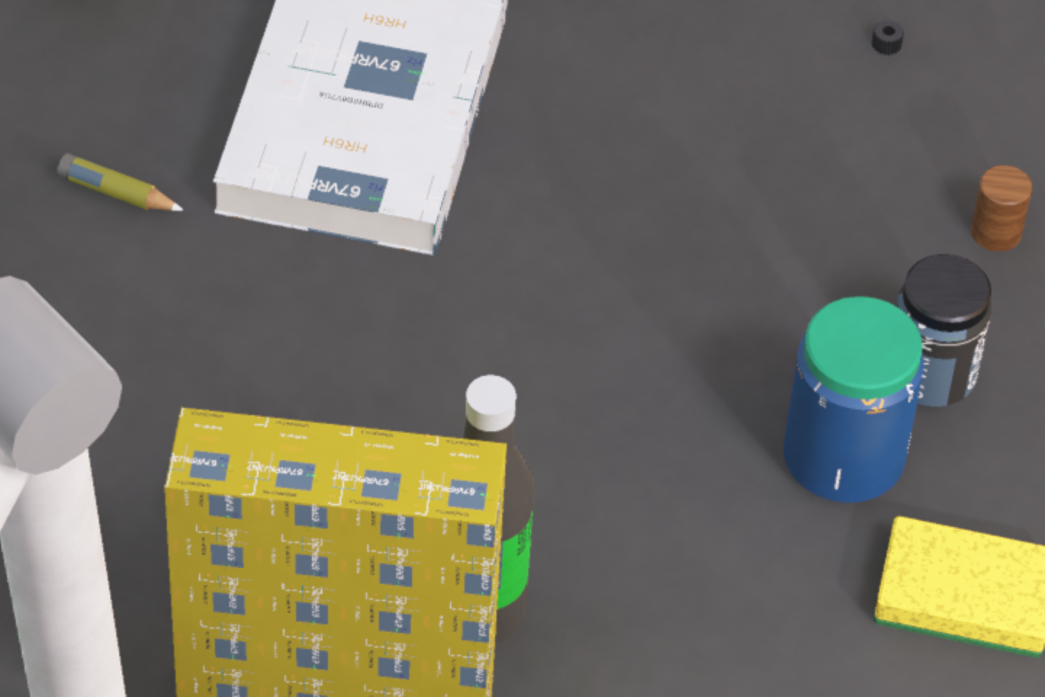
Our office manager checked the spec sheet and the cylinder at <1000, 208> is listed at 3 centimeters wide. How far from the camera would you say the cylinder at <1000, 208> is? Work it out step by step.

Physical span = 3.0 cm (given)
Endpoints: (975, 203), (1025, 213)
Apparent span = √((1025 − 975)² + (213 − 203)²) = 51 px
Focal length ≈ 3940 px
Depth = focal length × physical span ÷ apparent span = 3940 × 3.0 ÷ 51 = 231.8 cm
